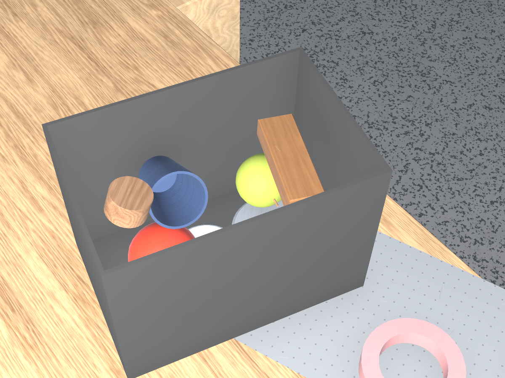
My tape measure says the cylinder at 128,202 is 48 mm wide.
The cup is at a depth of 942 mm.
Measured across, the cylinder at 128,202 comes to 48 mm.
